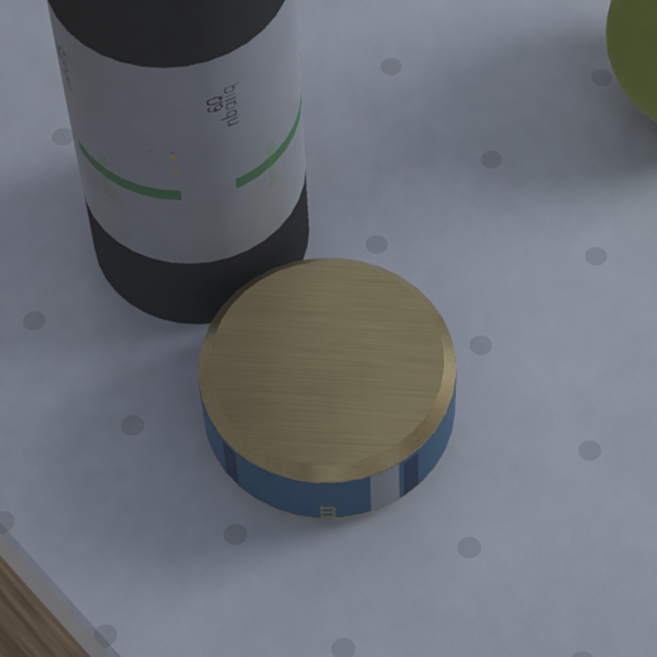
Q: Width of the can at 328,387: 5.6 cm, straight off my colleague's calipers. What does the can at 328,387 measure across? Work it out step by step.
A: Physical size ≈ 5.6 cm (as stated)
So the width is 5.6 cm.
